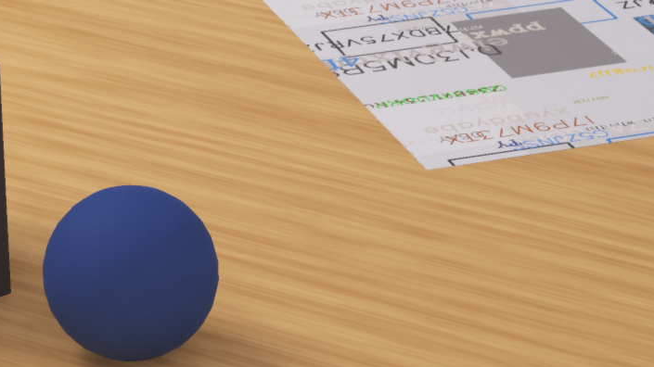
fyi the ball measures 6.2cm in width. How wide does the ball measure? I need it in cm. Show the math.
Real size = 6.2 cm (given)
No estimate is needed, so the answer is 6.2 cm.
